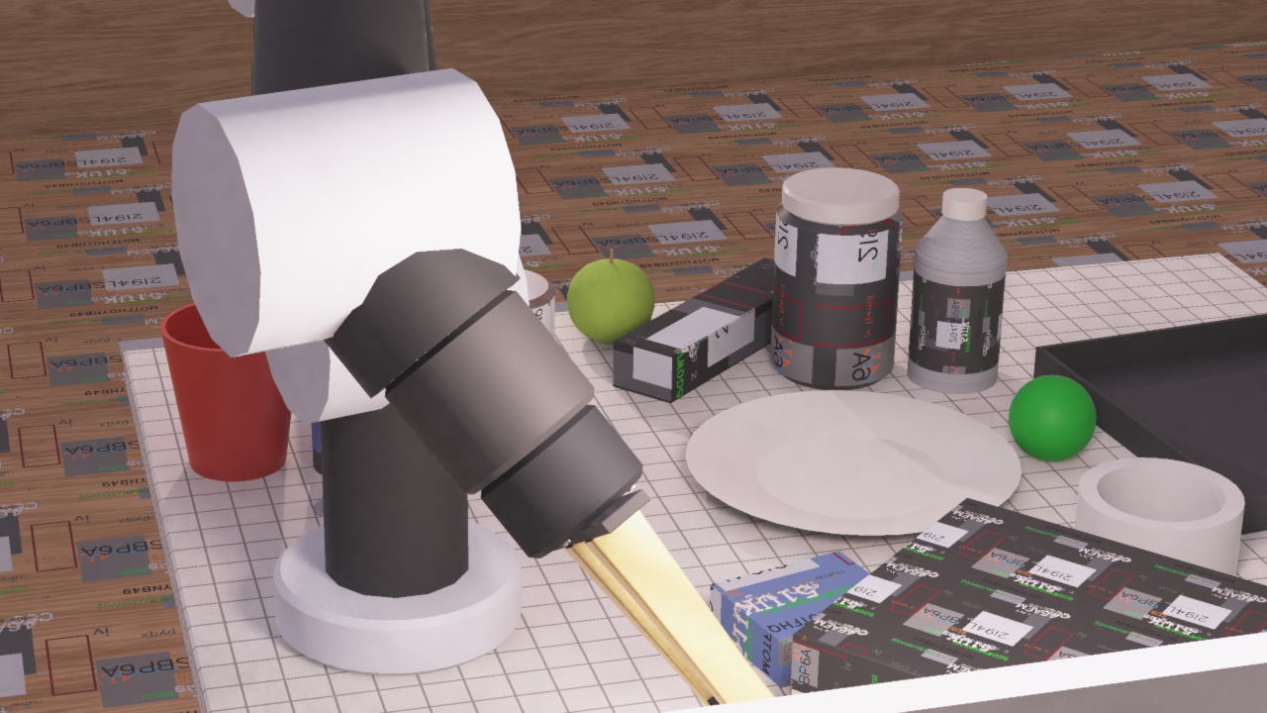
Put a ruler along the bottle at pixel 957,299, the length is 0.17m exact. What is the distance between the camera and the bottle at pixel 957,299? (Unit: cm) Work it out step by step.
Real size ≈ 17.0 cm (as stated)
Edge pixels: (951, 393), (965, 188)
Size in the image = sqrt((965 - 951)^2 + (393 - 188)^2) = 205 px
Focal length ≈ 2520 px
Distance = focal length * real size / size in the image = 2520 * 17.0 / 205 = 209.0 cm
